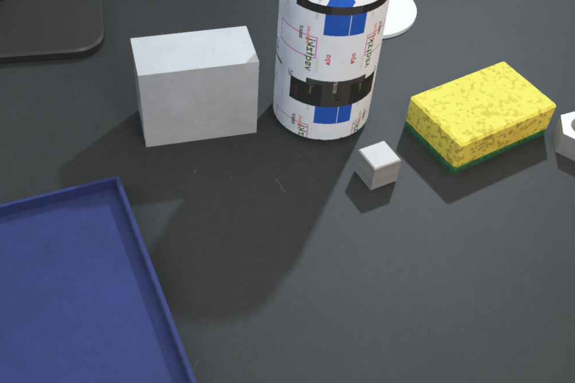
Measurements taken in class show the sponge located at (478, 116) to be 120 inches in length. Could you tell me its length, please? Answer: Roughly 4.2 inches. The 120 inches figure must have the wrong number or unit.
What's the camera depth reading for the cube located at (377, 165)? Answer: ~22.5 inches
